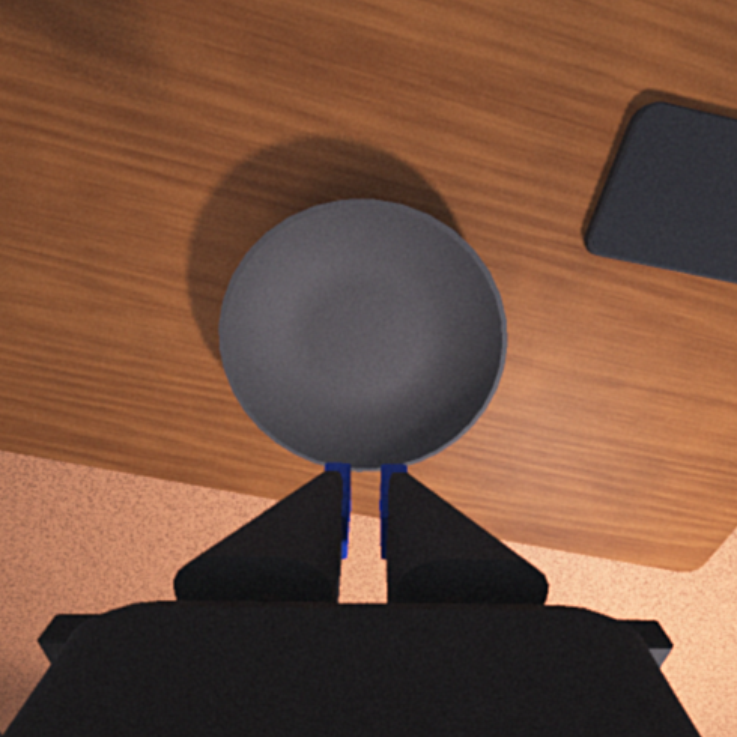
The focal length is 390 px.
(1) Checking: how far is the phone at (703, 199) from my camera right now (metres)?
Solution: In camera coordinates, the phone at (703, 199) has a depth of 0.215 meters.
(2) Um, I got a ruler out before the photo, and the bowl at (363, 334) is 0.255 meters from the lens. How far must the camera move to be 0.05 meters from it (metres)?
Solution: That comes to 0.205 meters.
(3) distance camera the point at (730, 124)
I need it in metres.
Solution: The point at (730, 124) has a depth from the camera of 0.201 meters.
